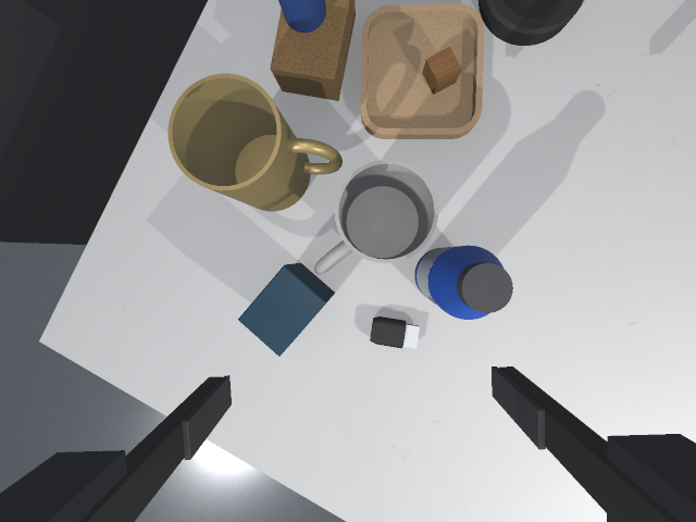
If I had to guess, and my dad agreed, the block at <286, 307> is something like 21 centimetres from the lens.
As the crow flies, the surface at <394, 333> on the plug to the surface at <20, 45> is 59 centimetres.
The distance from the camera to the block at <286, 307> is 27 centimetres.
